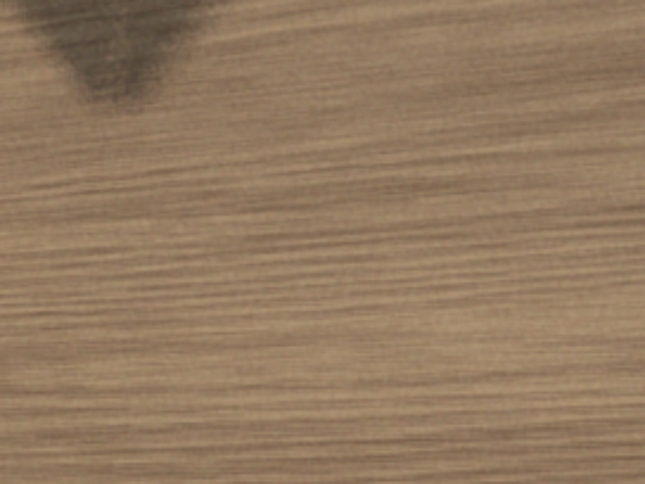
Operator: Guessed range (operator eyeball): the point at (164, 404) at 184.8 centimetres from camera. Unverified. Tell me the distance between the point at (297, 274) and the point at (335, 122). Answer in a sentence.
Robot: It comes to 3 centimetres.
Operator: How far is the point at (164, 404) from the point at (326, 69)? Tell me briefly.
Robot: Estimated: 7.8 centimetres.
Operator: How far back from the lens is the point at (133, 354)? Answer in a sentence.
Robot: It's 20.6 centimetres away.
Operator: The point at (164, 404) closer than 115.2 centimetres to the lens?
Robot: yes
